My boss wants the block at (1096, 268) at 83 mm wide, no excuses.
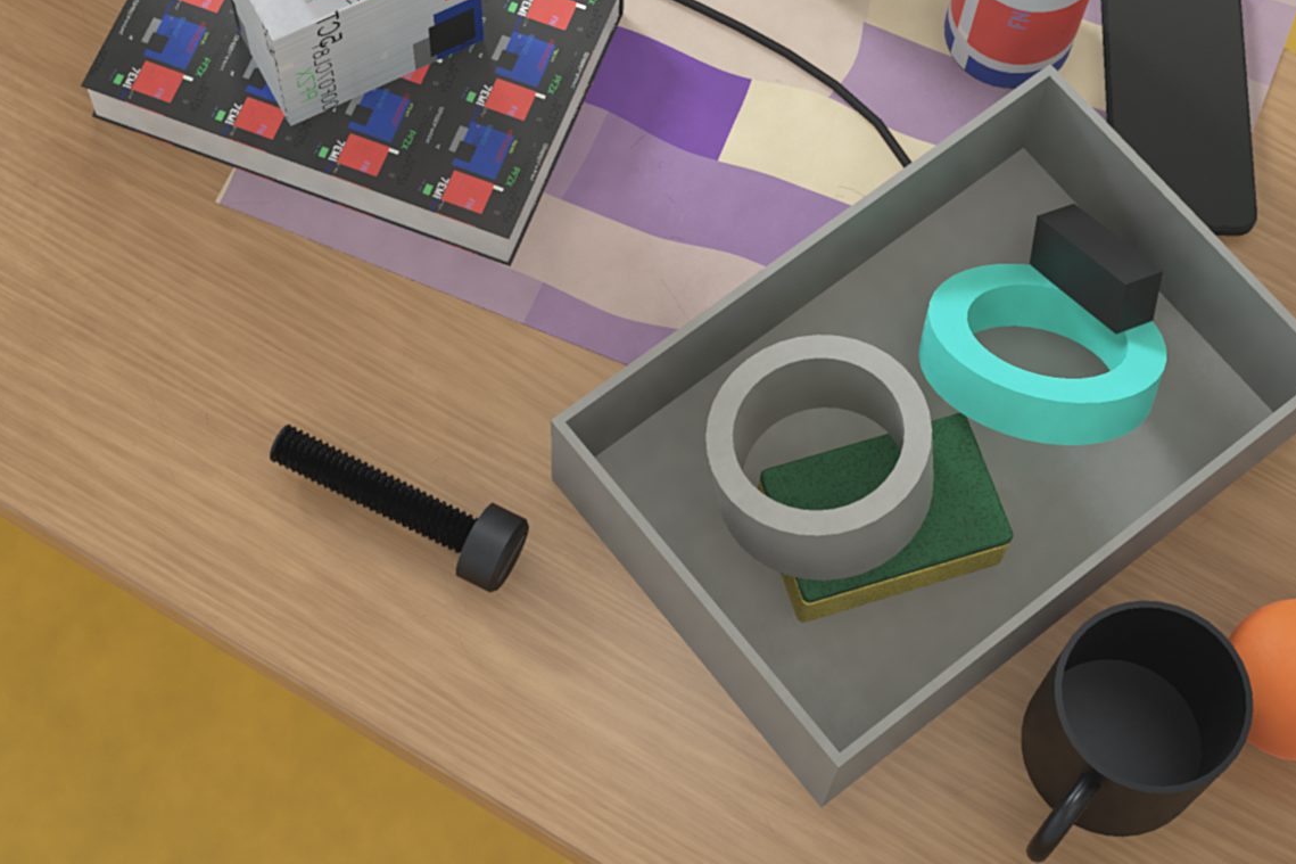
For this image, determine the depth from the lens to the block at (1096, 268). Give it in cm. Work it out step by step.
Physical size ~ 3.5 cm
Edges: (1072, 298), (1118, 237)
Apparent size = sqrt((1118 - 1072)**2 + (298 - 237)**2) = 76 px
Focal length ~ 2460 px
Distance from the camera = focal length * physical size / apparent size = 2460 * 3.5 / 76 = 113.3 cm
